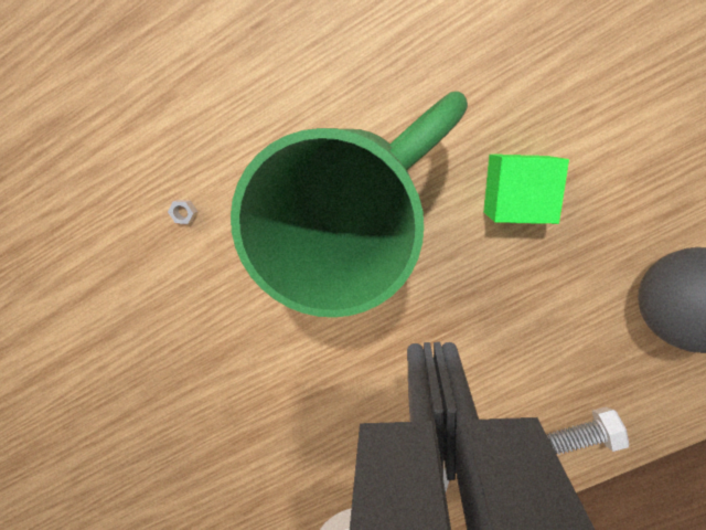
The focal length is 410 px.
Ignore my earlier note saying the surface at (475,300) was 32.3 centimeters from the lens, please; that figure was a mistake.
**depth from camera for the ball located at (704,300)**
Depth: 19.5 centimeters.

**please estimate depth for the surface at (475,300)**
About 26.3 centimeters.

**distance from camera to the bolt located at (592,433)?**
26.7 centimeters from the camera.

